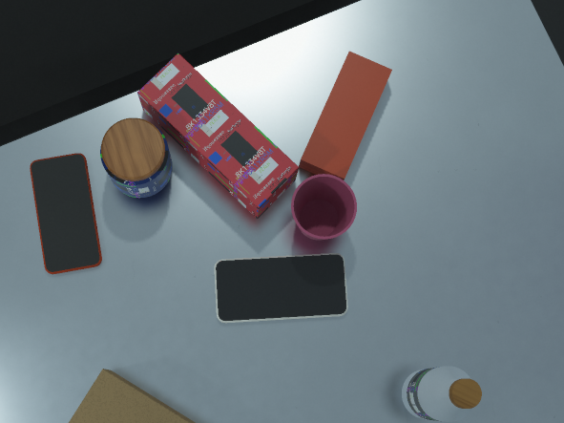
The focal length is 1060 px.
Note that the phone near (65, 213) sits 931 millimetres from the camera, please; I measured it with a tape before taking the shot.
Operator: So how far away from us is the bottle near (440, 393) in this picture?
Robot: 797 millimetres
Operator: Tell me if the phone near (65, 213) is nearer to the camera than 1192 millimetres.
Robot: yes
